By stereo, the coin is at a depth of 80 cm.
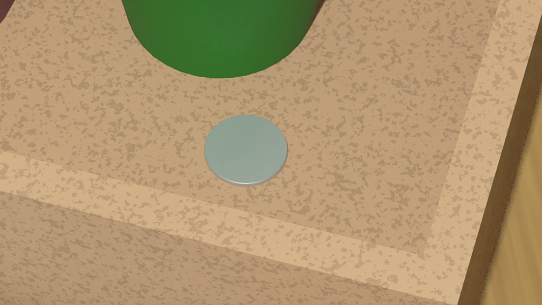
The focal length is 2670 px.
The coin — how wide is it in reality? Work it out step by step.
Depth = 80.0 cm (from the question)
Opposite edges: (204, 150), (287, 150)
Size in pixels = 287 − 204 = 83 px
Physical size = depth × size in pixels / focal length = 80.0 × 83 / 2670 = 2.5 cm
